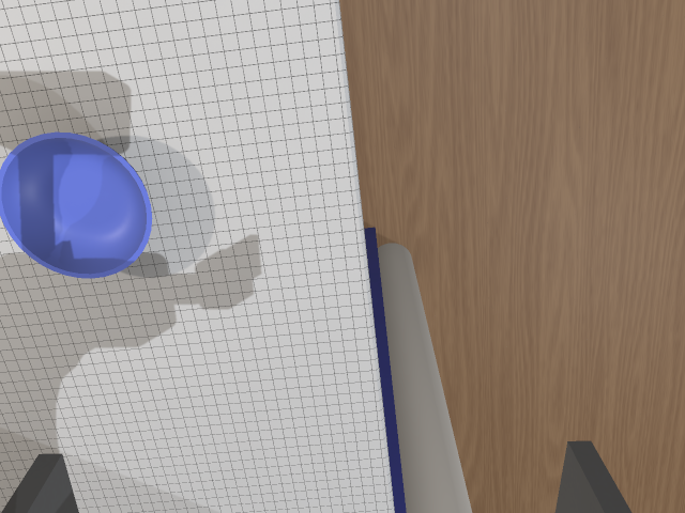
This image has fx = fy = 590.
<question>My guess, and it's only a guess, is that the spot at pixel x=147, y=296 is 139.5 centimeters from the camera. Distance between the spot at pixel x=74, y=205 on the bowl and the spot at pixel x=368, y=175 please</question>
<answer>88.7 centimeters</answer>
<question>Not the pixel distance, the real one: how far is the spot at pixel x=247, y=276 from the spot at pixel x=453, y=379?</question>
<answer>111.4 centimeters</answer>
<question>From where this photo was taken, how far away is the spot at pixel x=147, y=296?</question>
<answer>37.5 centimeters</answer>
